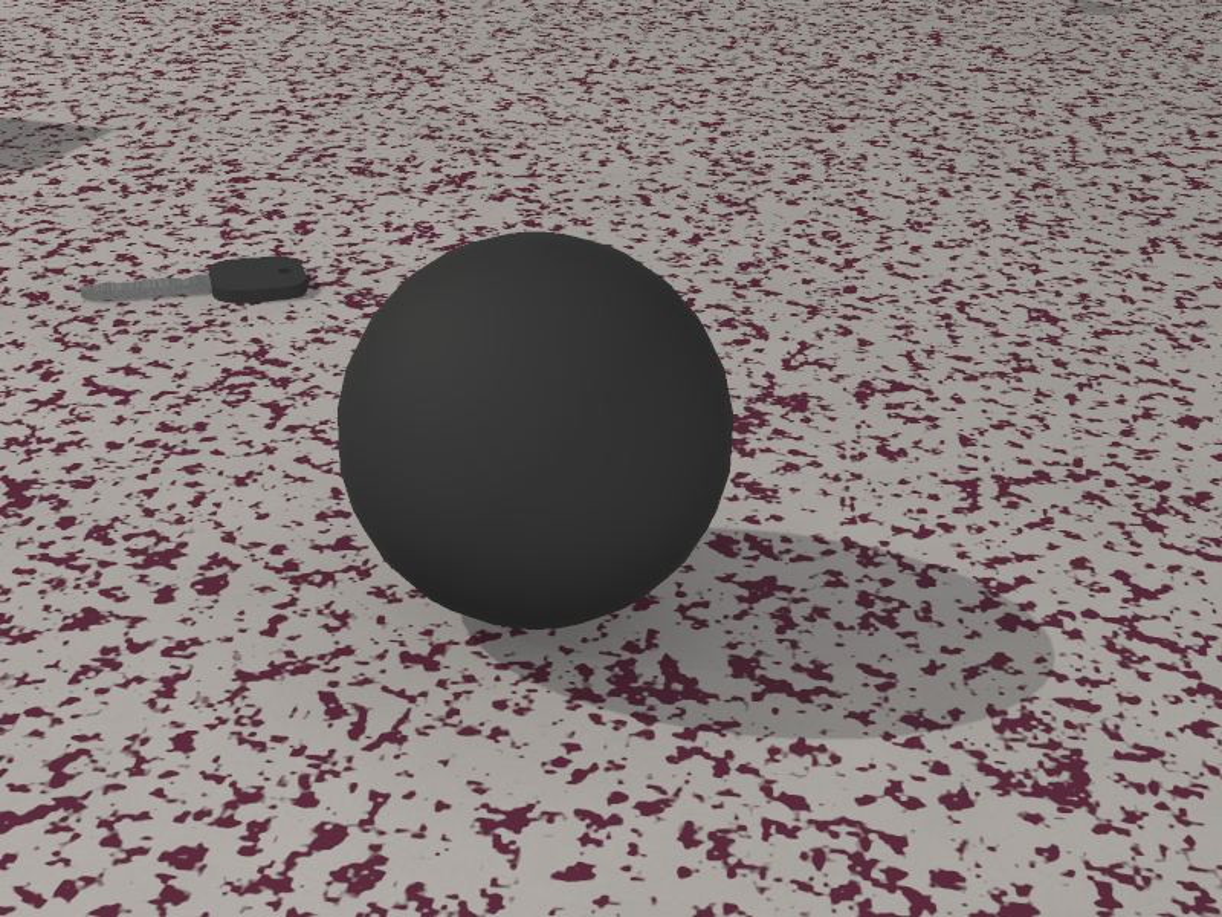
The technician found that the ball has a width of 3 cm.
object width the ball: 3 cm
